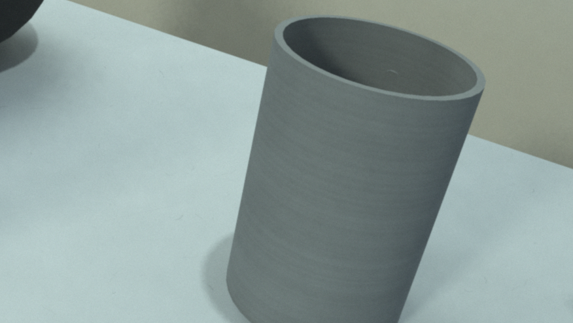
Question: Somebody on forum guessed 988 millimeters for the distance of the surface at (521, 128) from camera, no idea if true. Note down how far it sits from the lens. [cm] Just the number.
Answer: 70.9

